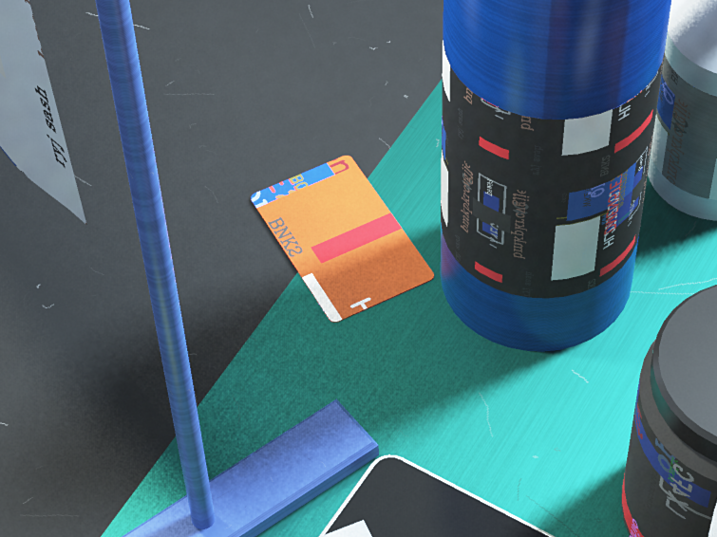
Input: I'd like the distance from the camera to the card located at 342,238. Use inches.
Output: Approx. 36 in
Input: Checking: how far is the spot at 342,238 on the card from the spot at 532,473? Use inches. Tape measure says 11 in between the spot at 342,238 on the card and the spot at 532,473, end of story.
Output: 11 in
